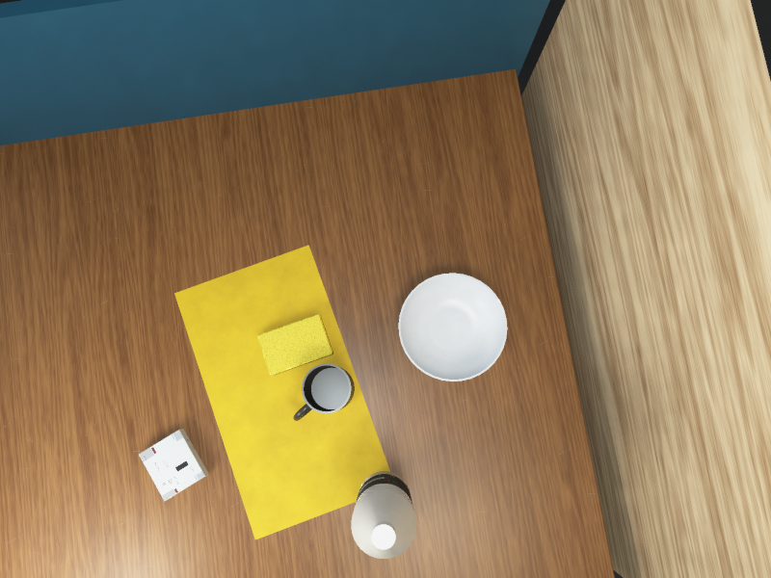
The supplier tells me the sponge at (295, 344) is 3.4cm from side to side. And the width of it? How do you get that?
Actual size = 3.4 cm, as given
There's nothing to calculate: the width is 3.4 cm.
